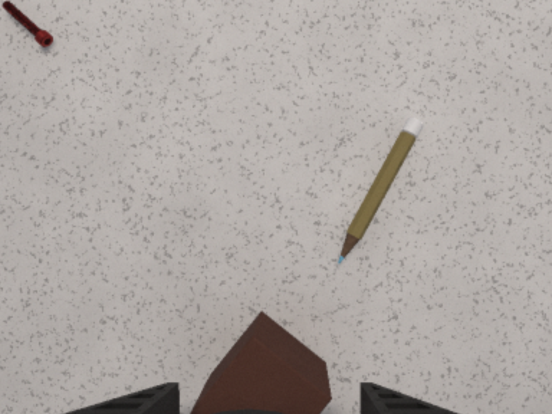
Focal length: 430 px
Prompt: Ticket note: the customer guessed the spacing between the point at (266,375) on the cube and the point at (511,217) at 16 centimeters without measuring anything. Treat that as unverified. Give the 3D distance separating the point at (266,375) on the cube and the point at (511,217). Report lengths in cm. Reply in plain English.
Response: Close to 17.7 centimeters.

